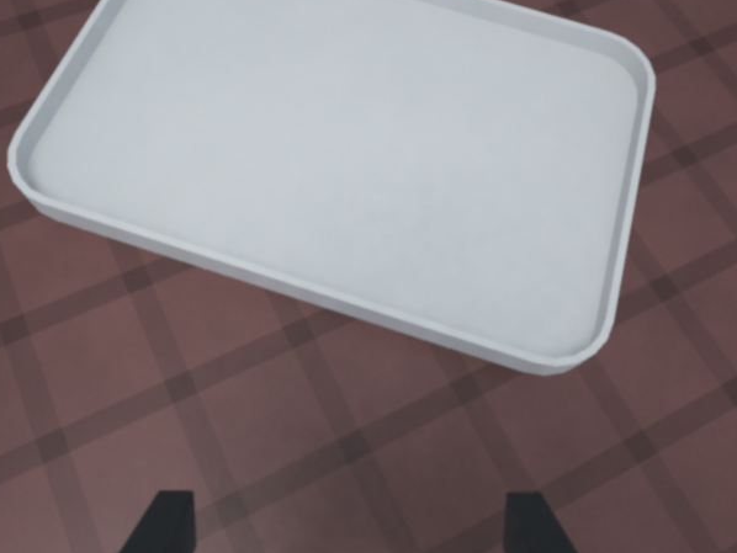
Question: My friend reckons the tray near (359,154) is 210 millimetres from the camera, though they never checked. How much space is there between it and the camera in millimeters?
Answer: The tray near (359,154) sits 263 millimetres from the camera.

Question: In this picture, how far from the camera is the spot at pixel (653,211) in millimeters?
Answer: The spot at pixel (653,211) sits 266 millimetres from the camera.

